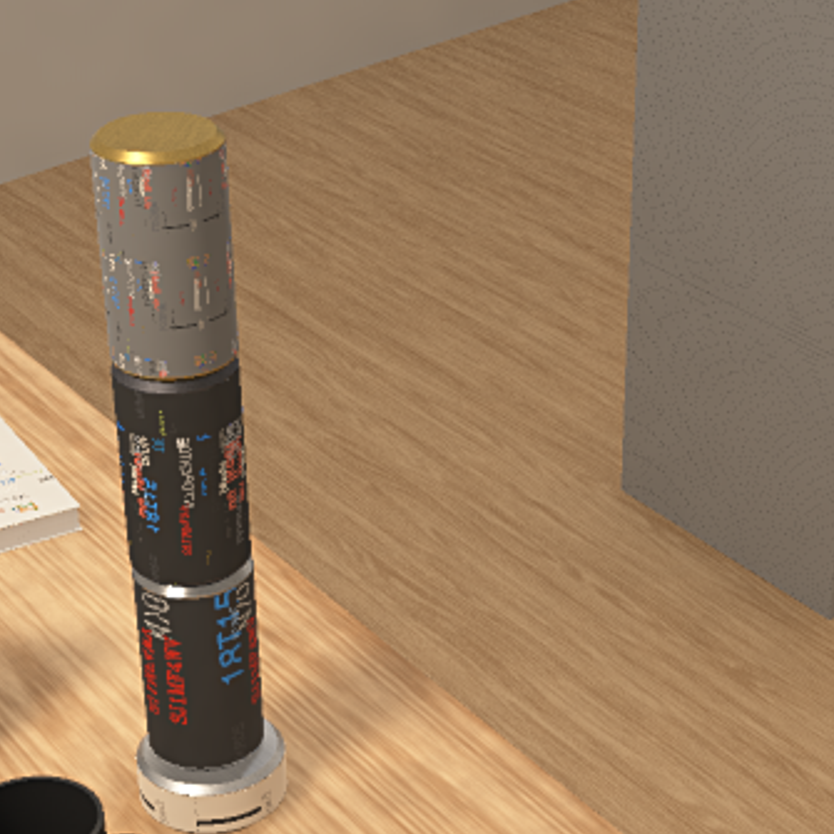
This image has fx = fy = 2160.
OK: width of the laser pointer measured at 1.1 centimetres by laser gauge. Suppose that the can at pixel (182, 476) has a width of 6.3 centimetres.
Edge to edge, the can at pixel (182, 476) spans 6.3 centimetres.
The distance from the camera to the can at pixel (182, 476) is 110.5 centimetres.
